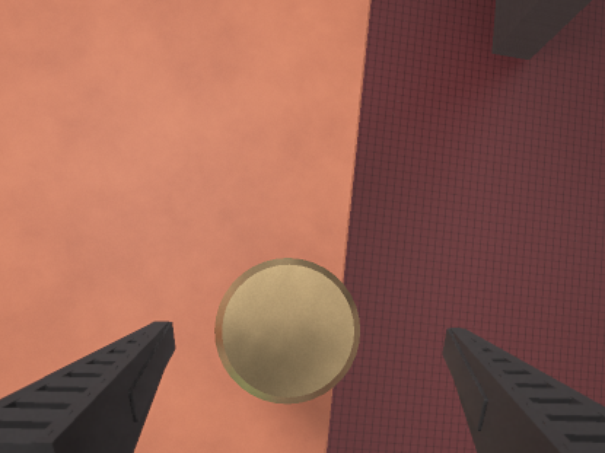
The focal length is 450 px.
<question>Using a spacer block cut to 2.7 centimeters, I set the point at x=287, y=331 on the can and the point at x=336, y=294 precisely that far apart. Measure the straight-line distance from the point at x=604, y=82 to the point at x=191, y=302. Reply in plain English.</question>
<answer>I get 108.4 centimeters.</answer>
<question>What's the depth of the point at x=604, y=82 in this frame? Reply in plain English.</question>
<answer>102 centimeters.</answer>
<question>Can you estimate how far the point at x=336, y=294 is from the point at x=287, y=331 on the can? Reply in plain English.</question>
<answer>From what you told me, 2.7 centimeters.</answer>
